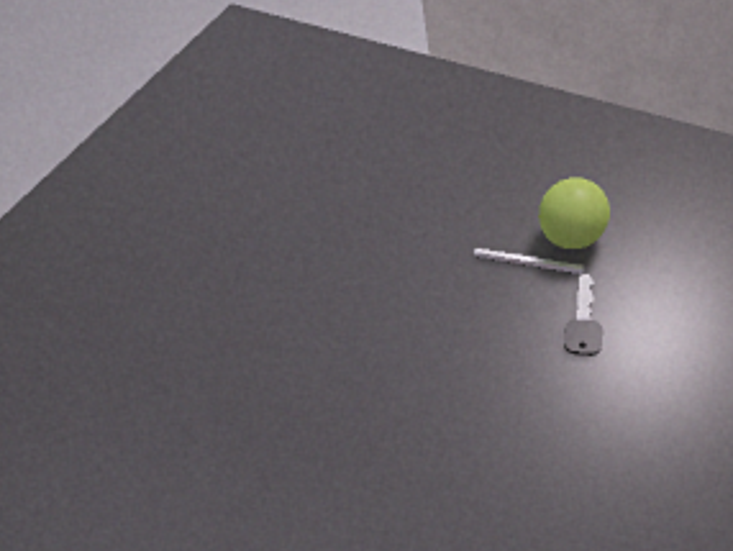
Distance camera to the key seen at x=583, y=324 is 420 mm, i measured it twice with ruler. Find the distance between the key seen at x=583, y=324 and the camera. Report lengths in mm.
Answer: 420 mm
